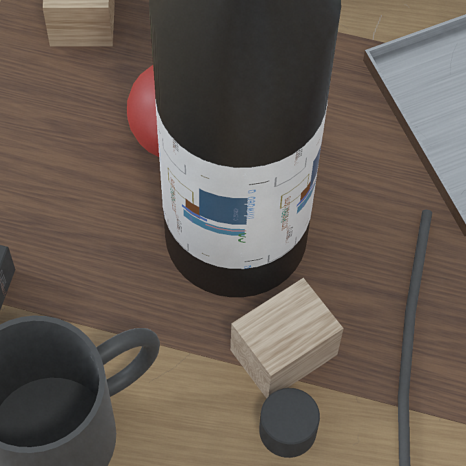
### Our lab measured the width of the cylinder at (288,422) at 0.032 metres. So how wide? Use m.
0.032 metres

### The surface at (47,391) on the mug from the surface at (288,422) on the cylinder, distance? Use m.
0.141 metres

